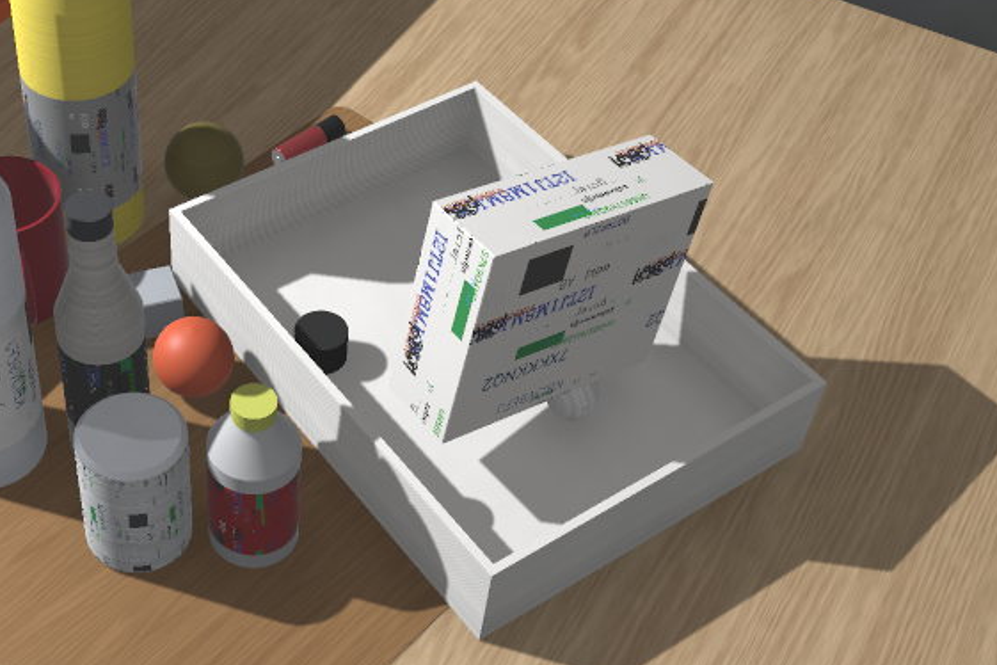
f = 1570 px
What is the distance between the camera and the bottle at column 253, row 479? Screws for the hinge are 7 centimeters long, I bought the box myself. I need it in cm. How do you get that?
Real span: about 6.0 cm
Edge pixels: (207, 474), (299, 474)
Span in pixels = 299 - 207 = 92 px
Depth = focal length * real span / span in pixels = 1570 * 6.0 / 92 = 102.4 cm
